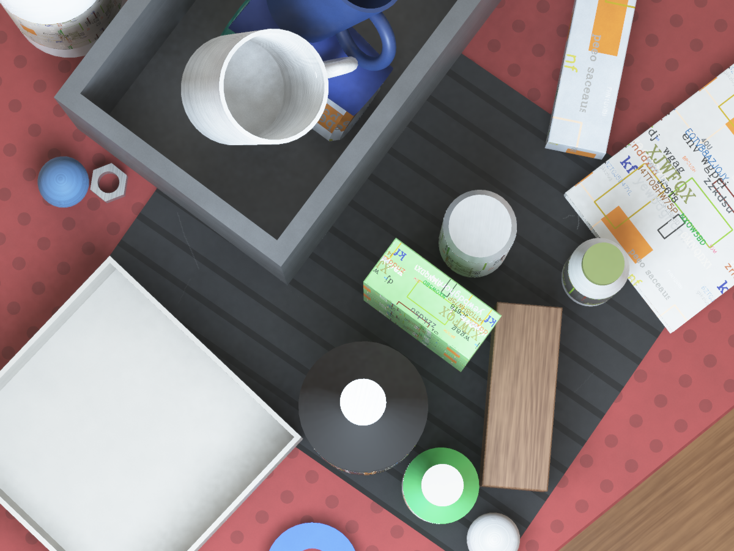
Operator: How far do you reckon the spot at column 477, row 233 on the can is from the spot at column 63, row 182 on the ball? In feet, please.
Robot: 1.1 ft
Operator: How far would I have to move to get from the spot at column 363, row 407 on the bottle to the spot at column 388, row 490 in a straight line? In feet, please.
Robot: 1 ft
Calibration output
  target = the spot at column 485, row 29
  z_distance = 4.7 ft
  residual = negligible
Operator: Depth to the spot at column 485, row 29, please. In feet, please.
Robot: 4.7 ft
